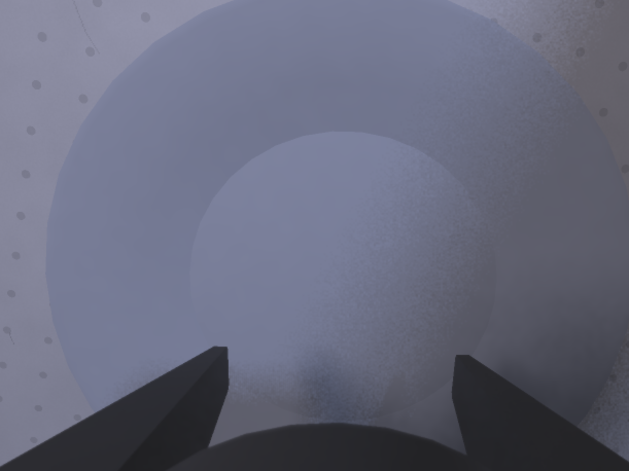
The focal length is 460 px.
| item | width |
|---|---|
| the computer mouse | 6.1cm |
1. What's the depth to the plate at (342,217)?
approx. 18.6cm
